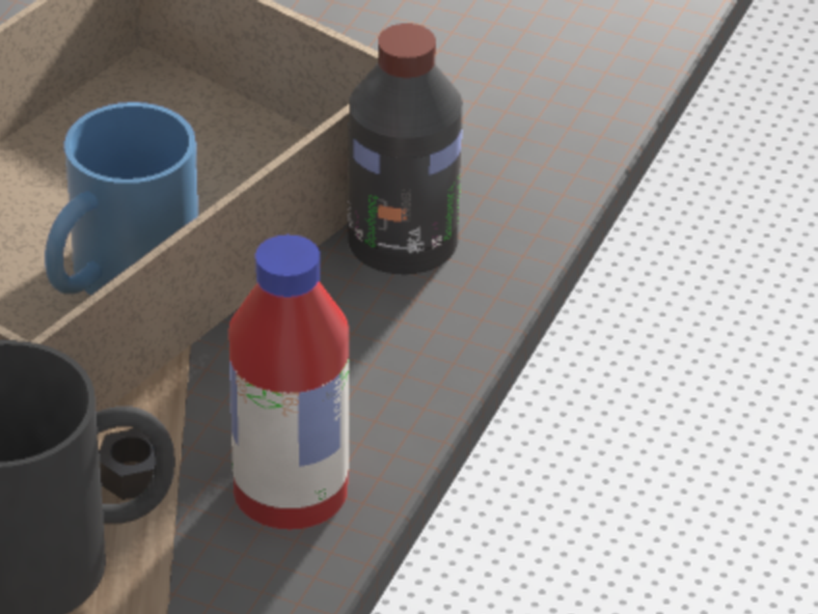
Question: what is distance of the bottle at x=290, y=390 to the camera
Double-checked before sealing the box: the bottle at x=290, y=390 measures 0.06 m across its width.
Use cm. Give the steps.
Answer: Real span = 6.0 cm (your figure)
Edge pixels: (230, 382), (348, 382)
Span in pixels = 348 - 230 = 118 px
Focal length ≈ 3250 px
Depth = focal length * real span / span in pixels = 3250 * 6.0 / 118 = 165.3 cm
